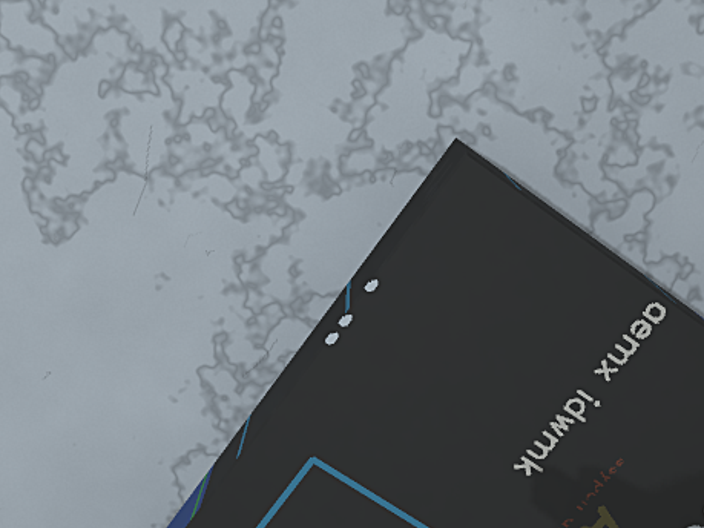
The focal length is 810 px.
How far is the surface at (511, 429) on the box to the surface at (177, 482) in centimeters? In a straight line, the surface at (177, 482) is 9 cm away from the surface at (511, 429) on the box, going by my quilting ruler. 9 cm
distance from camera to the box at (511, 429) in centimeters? approximately 19 cm
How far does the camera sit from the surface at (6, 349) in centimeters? approximately 21 cm
